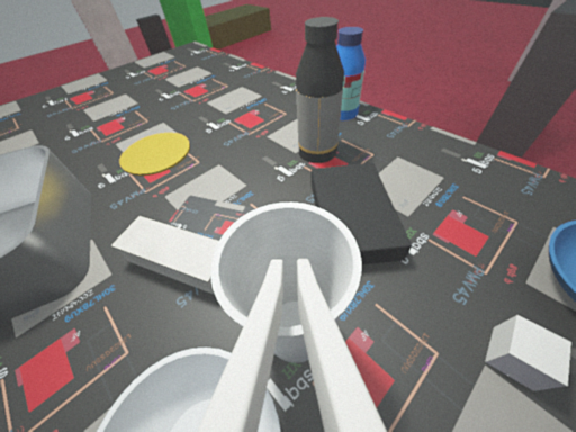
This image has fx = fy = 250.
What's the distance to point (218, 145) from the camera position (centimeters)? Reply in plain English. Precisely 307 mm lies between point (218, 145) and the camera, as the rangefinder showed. According to the information above, 30.7 cm.
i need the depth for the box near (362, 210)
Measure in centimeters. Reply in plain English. Depth: 20 cm.
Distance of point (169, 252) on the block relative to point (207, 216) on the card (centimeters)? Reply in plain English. I get 5.8 cm.
